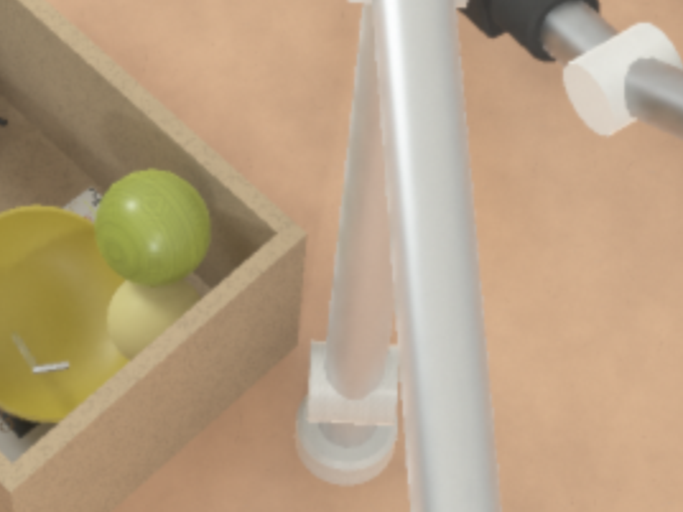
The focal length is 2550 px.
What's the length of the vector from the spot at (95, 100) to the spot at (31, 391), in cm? 20 centimeters or so.
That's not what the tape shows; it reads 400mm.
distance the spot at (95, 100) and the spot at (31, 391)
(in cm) It's 40 centimeters.
